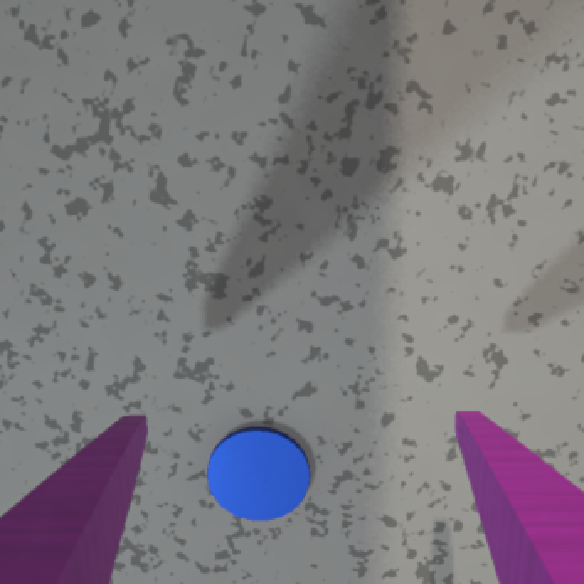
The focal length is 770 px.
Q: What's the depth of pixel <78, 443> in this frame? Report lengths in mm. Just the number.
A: 164
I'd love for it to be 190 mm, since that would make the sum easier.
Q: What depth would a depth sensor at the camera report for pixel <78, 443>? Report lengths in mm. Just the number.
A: 164
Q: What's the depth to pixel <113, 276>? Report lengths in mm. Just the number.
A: 153
